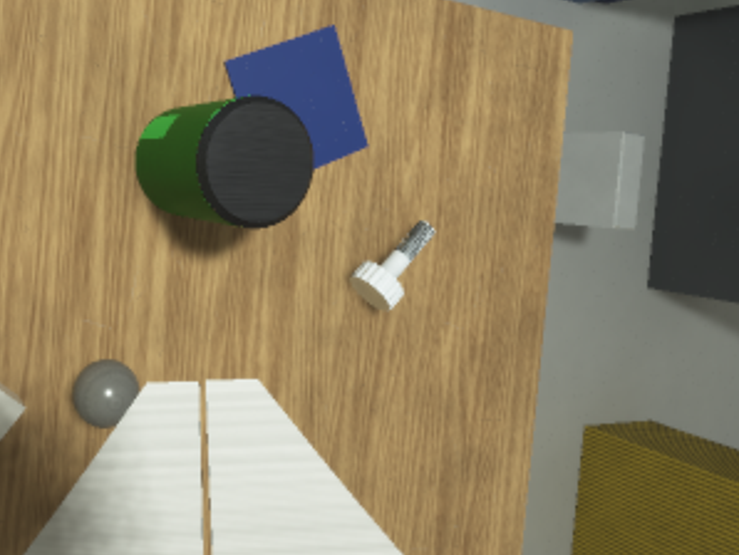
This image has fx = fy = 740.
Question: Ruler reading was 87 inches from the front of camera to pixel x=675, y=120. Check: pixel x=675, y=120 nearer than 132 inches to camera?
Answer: Yep

